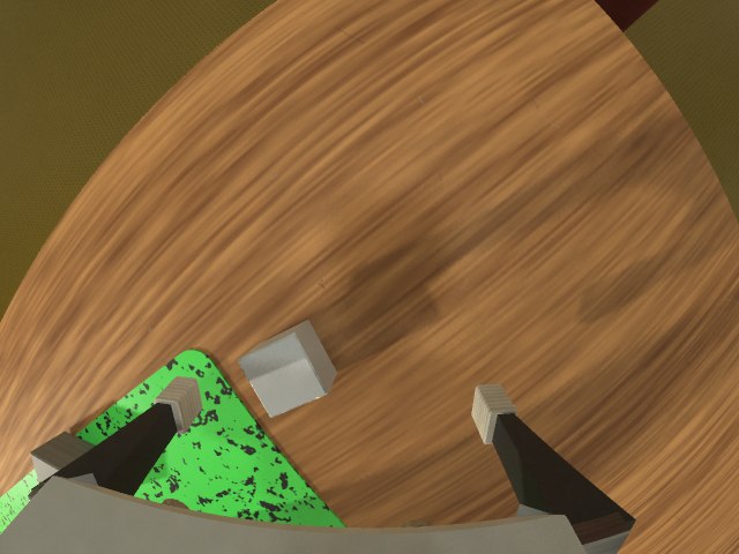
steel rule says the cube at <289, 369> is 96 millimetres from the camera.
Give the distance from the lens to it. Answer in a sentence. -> The camera is 96 millimetres from the cube at <289, 369>.
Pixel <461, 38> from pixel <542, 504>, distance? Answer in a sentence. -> It comes to 128 millimetres.
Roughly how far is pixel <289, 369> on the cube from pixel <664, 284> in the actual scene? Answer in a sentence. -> It comes to 129 millimetres.
